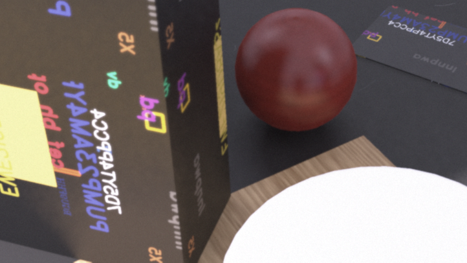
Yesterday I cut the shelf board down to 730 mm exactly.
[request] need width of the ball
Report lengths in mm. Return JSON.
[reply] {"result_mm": 57}
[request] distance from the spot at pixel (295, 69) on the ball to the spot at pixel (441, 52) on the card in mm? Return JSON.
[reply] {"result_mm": 119}
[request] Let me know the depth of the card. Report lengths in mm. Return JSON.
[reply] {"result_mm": 489}
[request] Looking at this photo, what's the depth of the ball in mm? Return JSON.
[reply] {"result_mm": 400}
